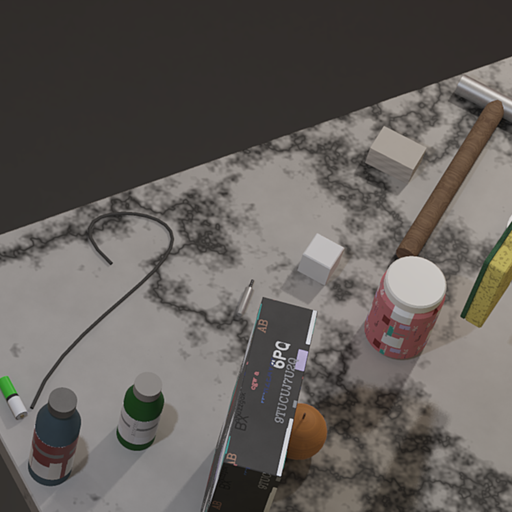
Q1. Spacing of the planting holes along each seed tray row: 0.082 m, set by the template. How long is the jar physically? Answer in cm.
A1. 12 centimetres.

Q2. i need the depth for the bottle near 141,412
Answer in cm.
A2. Around 256 centimetres.

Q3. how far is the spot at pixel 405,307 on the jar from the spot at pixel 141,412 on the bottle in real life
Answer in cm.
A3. I'd say 33 centimetres.

